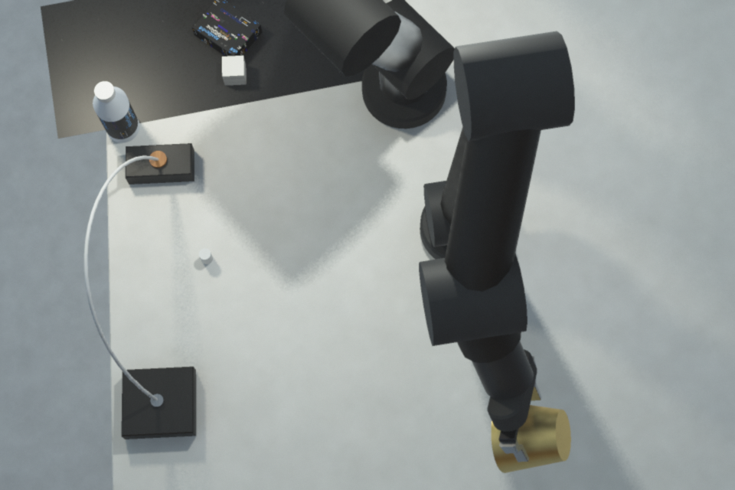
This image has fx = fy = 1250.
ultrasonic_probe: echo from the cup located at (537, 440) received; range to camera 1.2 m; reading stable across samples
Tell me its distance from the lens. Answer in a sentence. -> In camera coordinates, the cup located at (537, 440) has a depth of 1.2 m.
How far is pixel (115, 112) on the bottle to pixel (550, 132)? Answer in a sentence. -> Measured point to point, pixel (115, 112) on the bottle and pixel (550, 132) are 0.55 m apart.
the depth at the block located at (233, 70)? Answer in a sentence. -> In camera coordinates, the block located at (233, 70) has a depth of 1.62 m.
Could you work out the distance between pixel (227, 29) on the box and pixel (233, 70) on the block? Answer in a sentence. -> The vector from pixel (227, 29) on the box to pixel (233, 70) on the block has a length of 0.06 m.
